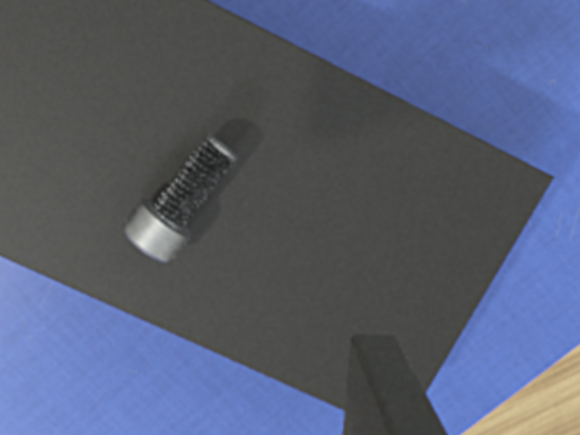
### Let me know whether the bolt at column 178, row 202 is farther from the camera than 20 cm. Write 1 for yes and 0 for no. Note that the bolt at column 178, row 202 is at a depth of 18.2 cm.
0

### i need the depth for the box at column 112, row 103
18.7 cm

